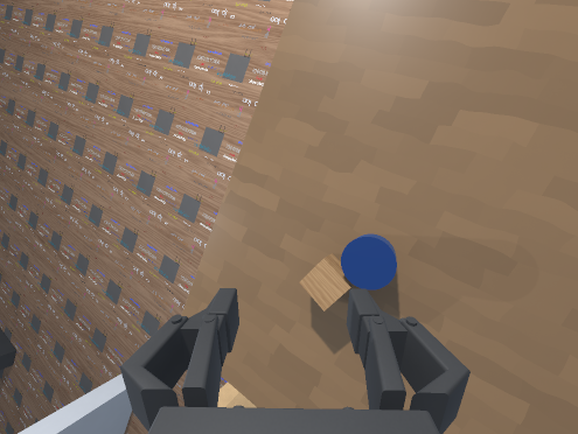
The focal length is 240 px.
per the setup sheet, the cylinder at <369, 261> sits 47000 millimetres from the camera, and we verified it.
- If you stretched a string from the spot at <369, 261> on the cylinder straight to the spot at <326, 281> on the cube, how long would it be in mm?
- It comes to 42 millimetres.
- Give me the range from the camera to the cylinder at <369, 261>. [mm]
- That 47000 millimetres doesn't fit this picture. I'd estimate 199 millimetres.
